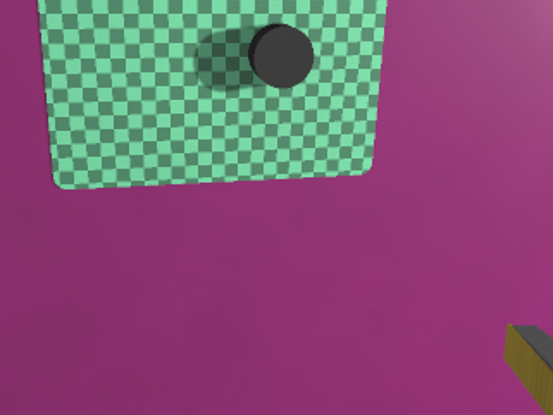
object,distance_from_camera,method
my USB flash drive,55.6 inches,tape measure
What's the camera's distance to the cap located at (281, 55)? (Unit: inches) The cap located at (281, 55) sits about 15 inches away.
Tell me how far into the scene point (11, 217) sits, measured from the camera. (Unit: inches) Roughly 15.6 inches.
